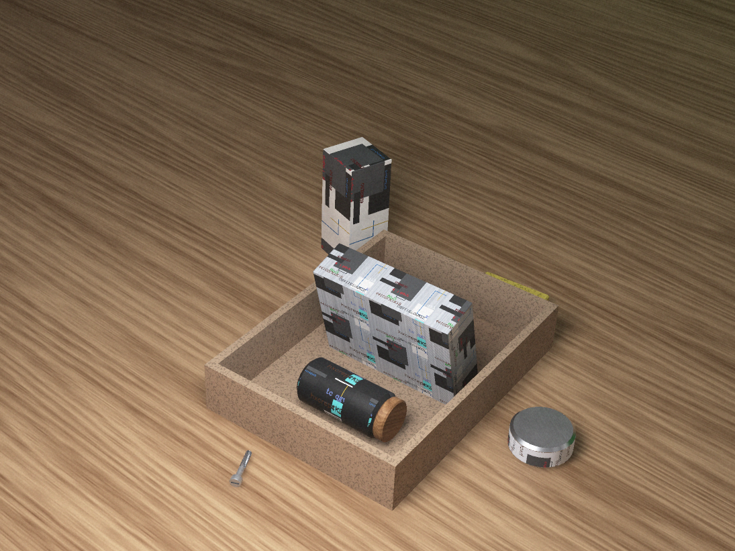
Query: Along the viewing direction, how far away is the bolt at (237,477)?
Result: 1.54 m
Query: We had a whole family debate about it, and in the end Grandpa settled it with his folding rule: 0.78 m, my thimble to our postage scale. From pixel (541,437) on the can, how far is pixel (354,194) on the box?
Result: 0.47 m
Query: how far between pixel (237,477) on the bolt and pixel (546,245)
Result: 0.71 m
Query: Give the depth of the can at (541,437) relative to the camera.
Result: 1.59 m
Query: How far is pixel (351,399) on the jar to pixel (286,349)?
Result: 0.19 m
